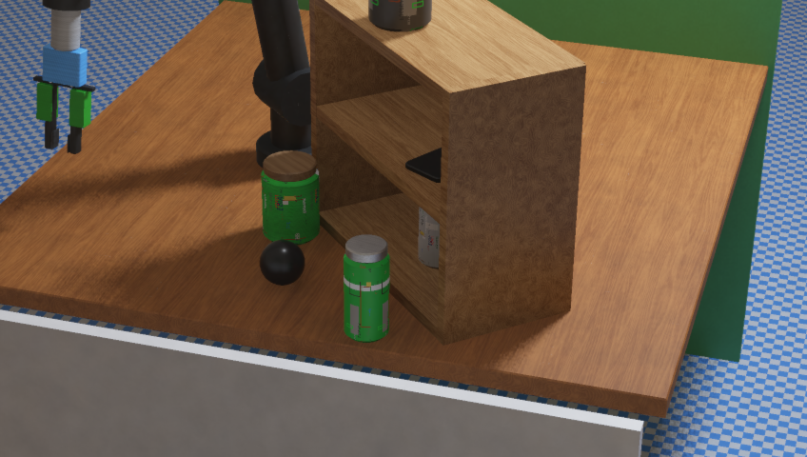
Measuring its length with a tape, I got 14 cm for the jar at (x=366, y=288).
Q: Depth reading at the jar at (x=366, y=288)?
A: 225 cm.
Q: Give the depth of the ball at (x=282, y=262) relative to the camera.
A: 238 cm.
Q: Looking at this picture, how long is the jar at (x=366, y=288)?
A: 14 cm.
